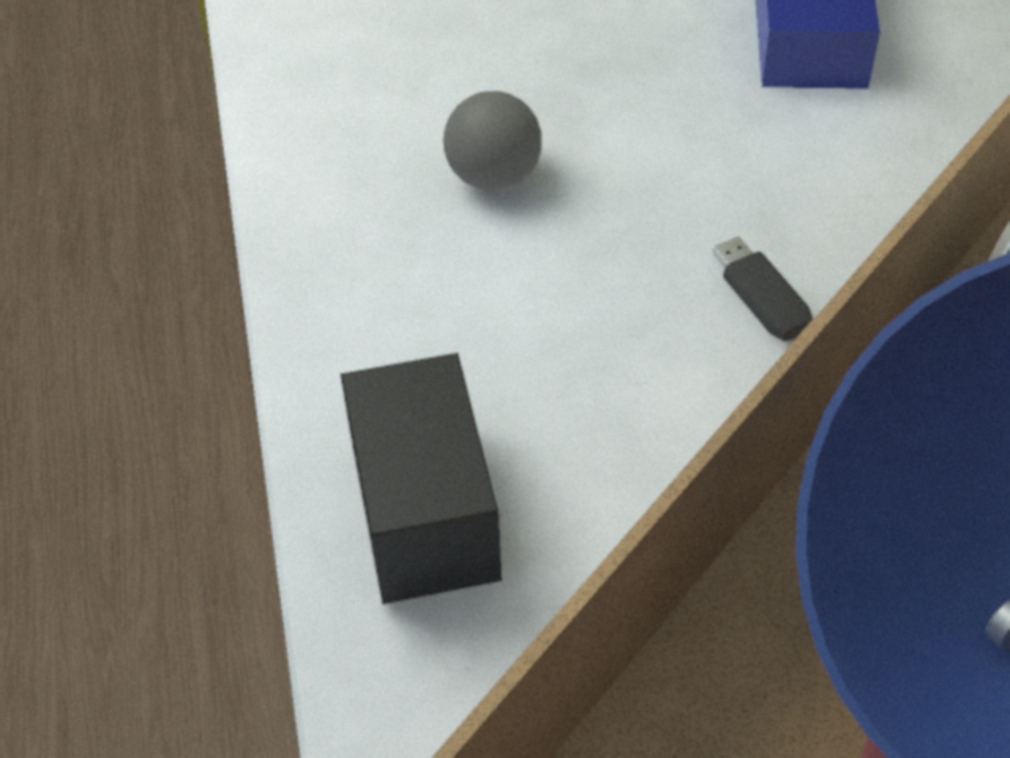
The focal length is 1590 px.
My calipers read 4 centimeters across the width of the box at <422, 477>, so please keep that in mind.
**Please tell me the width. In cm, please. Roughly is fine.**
4 centimeters

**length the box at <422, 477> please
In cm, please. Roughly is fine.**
8 centimeters

